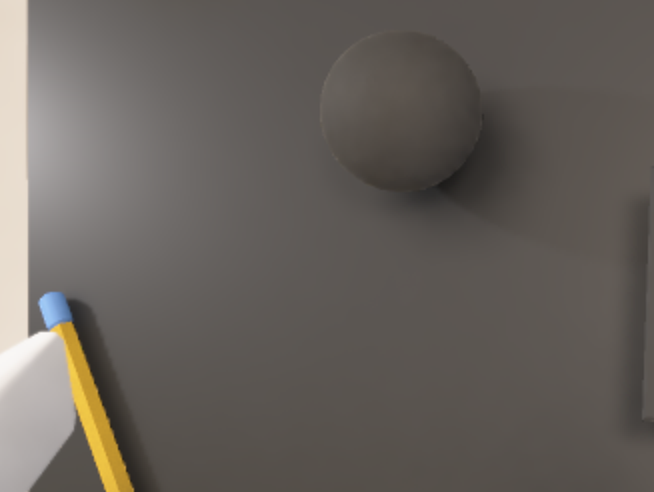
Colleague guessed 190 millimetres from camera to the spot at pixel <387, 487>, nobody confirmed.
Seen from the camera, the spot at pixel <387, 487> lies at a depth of 225 millimetres.
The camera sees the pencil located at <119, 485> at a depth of 252 millimetres.
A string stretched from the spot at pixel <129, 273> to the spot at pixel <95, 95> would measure 65 millimetres.
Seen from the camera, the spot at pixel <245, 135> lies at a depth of 267 millimetres.
